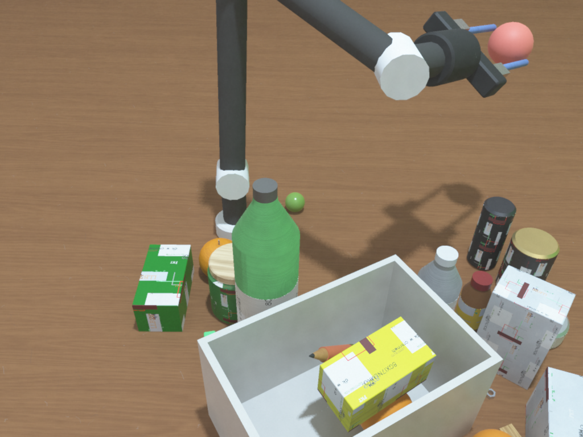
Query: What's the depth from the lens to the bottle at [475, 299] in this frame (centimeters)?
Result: 81.4cm
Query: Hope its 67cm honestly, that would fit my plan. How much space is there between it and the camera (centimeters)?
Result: 81.4cm
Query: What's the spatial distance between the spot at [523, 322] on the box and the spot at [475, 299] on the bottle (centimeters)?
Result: 9.4cm
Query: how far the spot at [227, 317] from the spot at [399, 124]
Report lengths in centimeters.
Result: 74.4cm
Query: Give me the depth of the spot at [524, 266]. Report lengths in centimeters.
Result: 87cm
